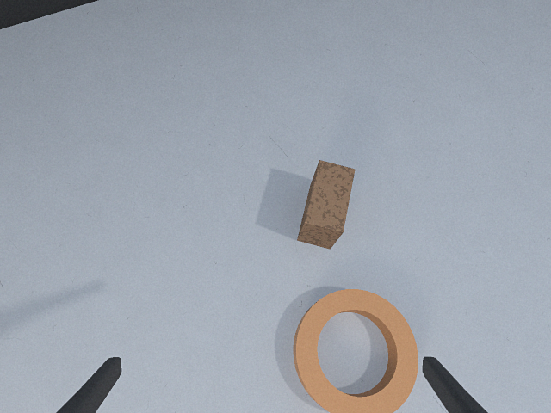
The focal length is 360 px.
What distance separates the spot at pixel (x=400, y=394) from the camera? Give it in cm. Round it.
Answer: Roughly 33 centimeters
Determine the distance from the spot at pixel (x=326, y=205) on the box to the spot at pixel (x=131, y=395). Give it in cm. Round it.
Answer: Roughly 25 centimeters
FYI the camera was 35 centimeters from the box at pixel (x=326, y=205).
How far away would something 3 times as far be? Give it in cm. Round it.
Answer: 105 centimeters
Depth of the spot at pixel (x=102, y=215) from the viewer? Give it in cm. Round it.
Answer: Roughly 39 centimeters
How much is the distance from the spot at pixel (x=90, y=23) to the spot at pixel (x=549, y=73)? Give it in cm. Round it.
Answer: Roughly 65 centimeters
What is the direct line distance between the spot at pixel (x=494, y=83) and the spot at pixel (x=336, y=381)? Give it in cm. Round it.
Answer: Roughly 45 centimeters
